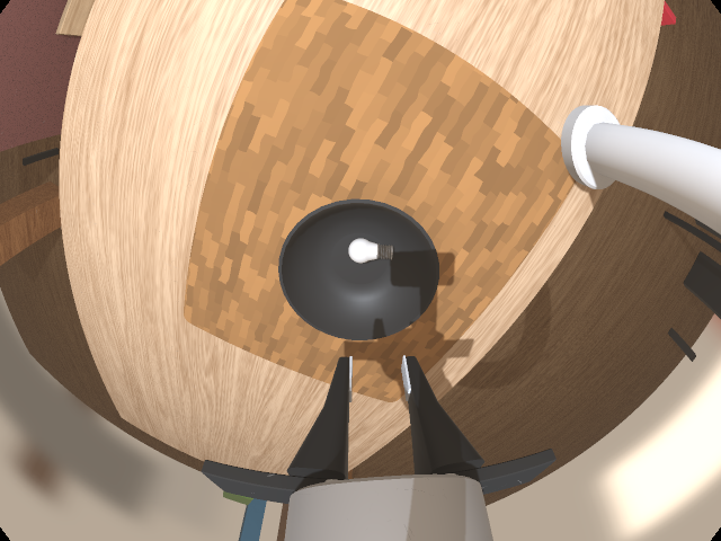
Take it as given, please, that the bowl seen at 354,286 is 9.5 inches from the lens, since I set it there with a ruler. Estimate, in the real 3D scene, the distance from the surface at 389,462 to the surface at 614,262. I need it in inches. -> About 78.2 inches.
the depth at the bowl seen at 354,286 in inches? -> 9.5 inches.
